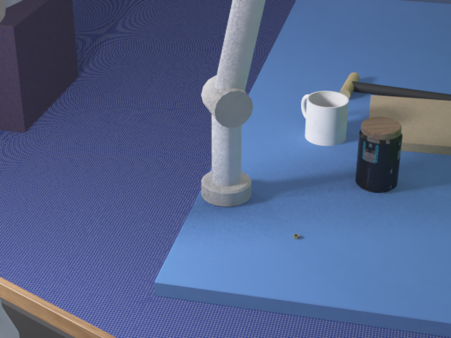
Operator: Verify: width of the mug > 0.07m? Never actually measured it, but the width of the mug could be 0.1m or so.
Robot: yes
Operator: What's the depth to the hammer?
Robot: It's about 2.1m away.
